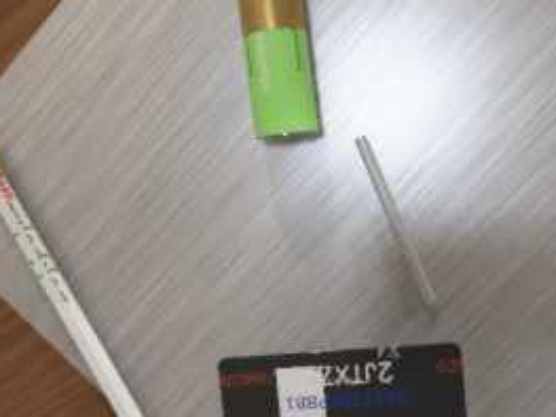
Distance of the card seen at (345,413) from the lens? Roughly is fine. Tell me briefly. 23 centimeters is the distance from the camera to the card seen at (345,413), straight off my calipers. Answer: 23 centimeters, as you mentioned.
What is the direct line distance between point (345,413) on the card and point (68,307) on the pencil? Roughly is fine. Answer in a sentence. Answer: I get 10 centimeters.
